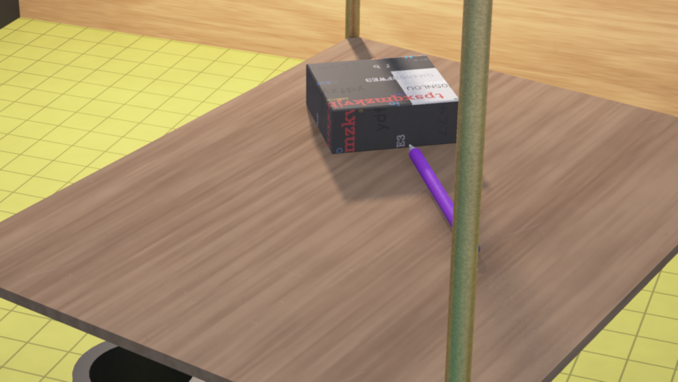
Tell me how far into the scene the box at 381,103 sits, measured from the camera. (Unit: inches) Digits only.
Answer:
34.7
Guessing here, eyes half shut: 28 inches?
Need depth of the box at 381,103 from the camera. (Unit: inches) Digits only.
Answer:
34.7
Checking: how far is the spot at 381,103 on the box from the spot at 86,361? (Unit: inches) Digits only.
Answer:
13.8
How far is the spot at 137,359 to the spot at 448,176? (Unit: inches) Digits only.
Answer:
14.6
